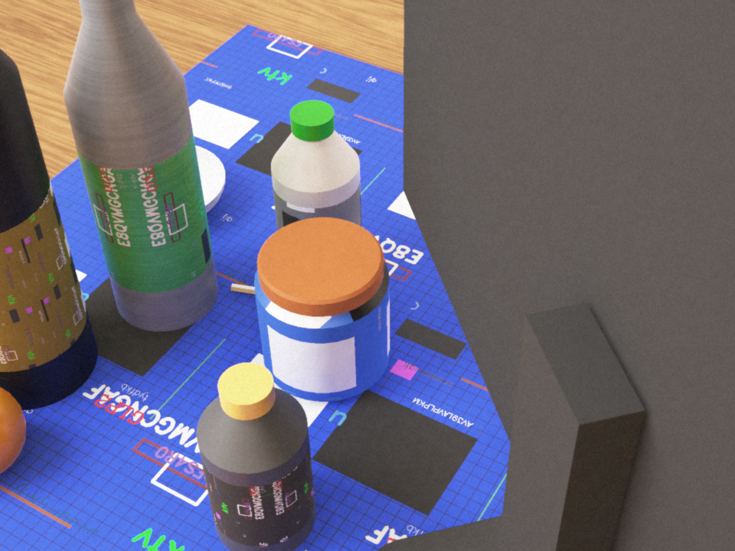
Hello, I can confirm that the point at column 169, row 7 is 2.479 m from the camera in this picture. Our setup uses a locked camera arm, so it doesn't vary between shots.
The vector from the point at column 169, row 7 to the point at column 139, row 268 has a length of 1.918 m.
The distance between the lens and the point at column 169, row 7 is 2.479 m.
